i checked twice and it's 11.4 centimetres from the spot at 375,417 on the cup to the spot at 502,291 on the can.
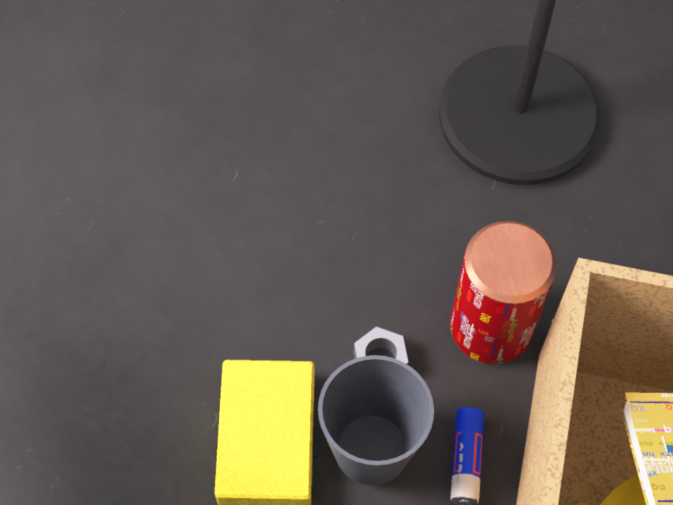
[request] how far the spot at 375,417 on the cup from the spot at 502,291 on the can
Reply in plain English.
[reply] 11.4 centimetres
